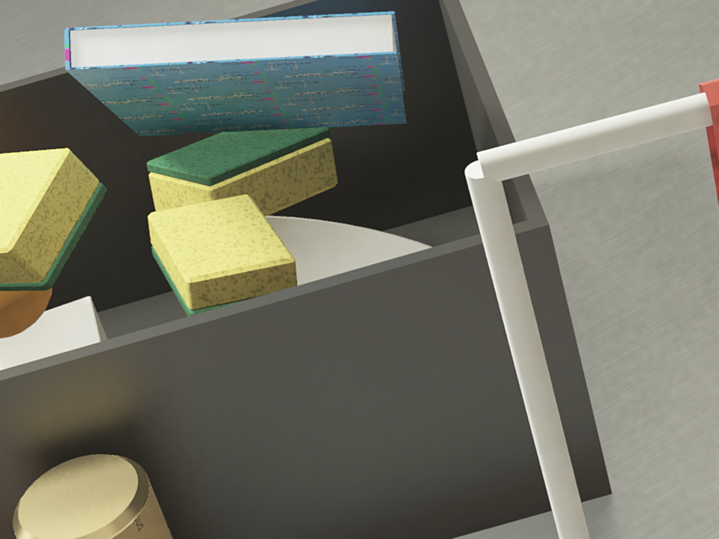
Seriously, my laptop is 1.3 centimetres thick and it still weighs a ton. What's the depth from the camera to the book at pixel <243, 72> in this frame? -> Somewhere near 96.2 centimetres.
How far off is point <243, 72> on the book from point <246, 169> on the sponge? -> They're about 15.7 centimetres apart.
